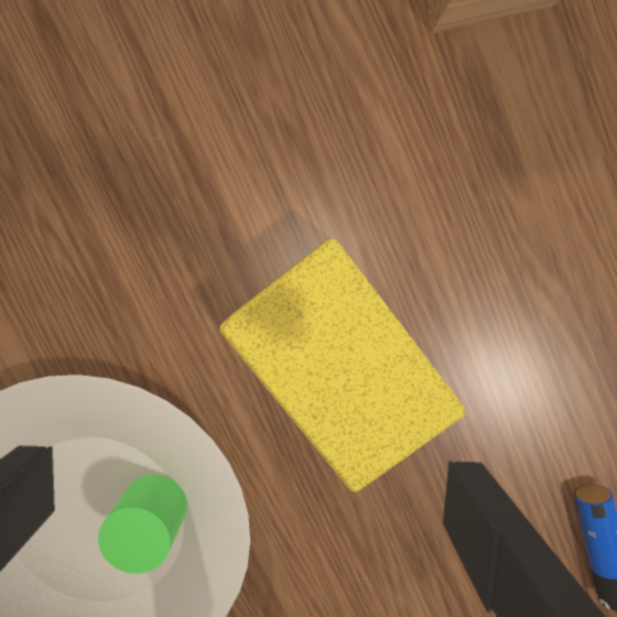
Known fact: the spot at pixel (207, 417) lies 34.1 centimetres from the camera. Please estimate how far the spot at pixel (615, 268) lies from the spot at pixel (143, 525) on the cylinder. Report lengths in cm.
I get 35.6 centimetres.
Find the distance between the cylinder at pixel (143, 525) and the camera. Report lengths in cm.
29.9 centimetres from the camera.
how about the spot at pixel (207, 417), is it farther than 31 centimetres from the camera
yes
